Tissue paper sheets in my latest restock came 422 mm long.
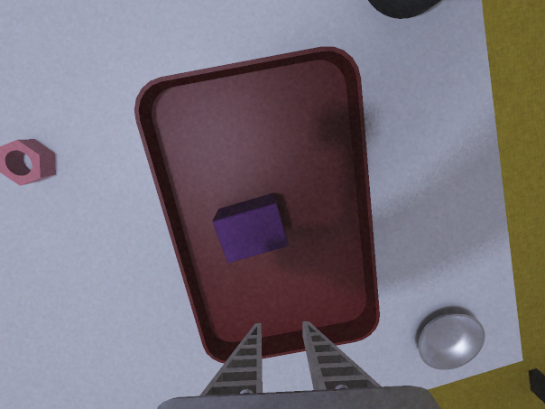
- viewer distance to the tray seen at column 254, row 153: 270 mm.
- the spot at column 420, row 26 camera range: 250 mm.
